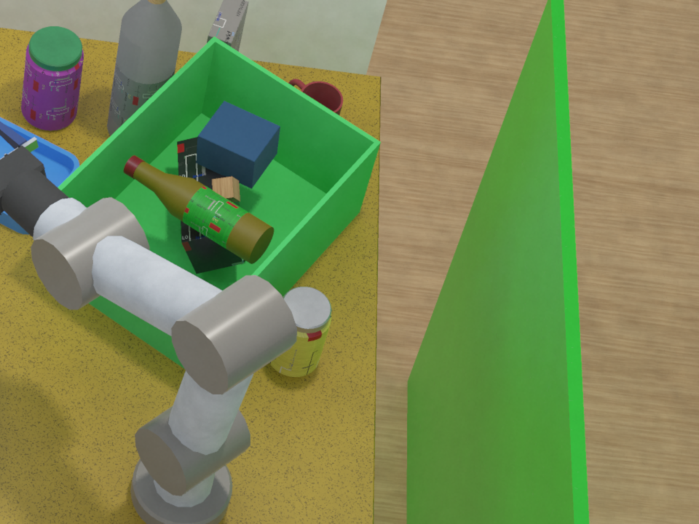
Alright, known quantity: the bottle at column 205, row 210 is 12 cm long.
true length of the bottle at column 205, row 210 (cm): 12
